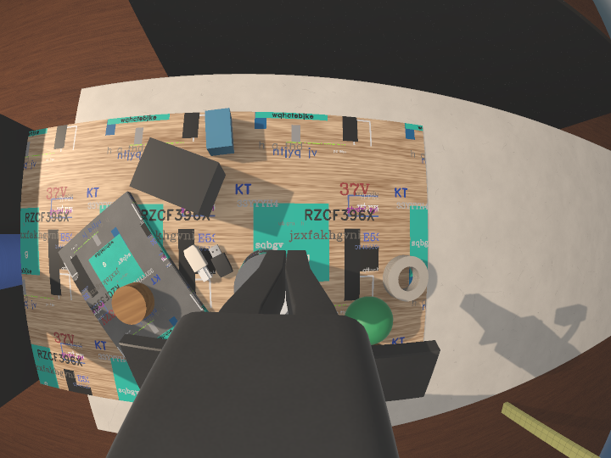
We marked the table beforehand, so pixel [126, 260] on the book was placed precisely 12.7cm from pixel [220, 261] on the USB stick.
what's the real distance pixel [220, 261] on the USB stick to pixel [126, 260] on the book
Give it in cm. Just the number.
12.7
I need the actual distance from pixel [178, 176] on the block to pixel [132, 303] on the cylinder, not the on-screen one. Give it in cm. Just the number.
16.1
